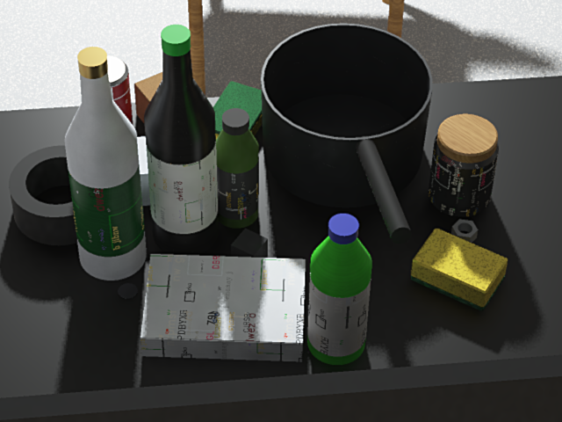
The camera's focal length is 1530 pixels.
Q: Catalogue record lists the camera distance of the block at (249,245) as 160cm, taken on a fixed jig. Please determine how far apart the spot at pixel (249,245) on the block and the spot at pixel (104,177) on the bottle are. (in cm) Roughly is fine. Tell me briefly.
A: 19cm
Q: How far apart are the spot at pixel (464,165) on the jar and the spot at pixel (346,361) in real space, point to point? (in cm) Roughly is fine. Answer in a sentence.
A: I get 25cm.
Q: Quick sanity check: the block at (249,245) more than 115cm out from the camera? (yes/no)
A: yes
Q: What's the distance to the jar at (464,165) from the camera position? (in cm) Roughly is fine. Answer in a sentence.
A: That's 161cm.
